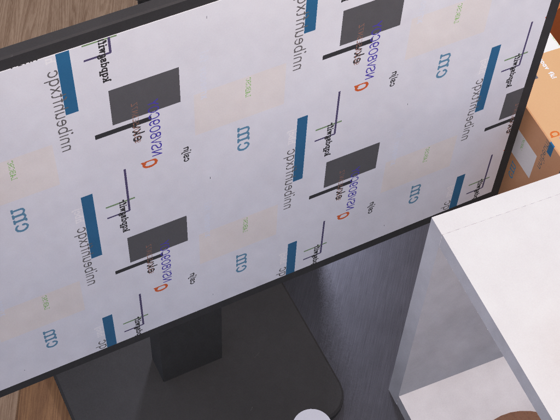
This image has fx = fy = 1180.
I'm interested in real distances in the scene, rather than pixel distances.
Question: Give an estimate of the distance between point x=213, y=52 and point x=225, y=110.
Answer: 57 mm

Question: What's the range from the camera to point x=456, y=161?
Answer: 924 mm

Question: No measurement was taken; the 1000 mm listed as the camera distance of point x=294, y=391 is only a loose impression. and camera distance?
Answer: 1010 mm

